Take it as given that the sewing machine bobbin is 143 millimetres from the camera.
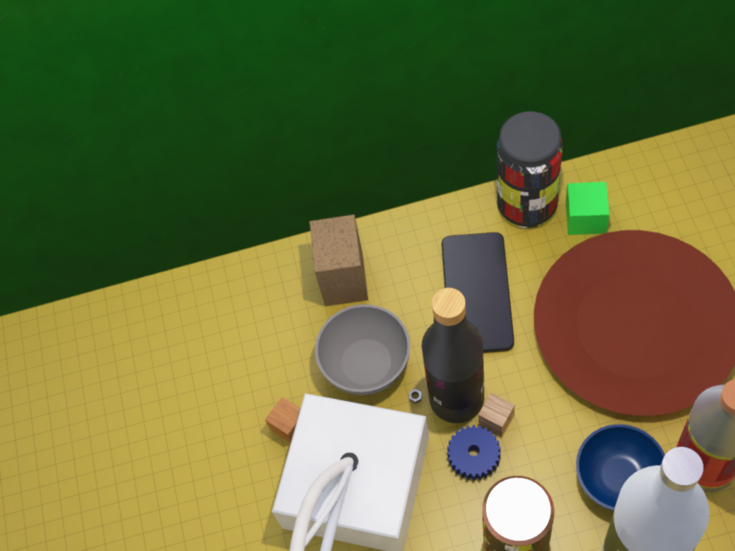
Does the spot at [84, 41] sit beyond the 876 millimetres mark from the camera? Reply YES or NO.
YES
